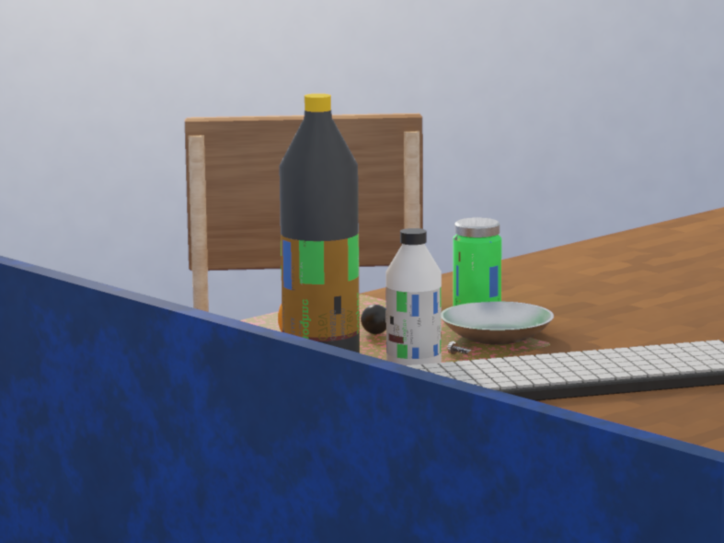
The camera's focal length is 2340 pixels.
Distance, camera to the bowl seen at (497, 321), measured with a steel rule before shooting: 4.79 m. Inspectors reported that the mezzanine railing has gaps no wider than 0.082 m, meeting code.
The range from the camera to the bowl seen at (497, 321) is 4.79 m.
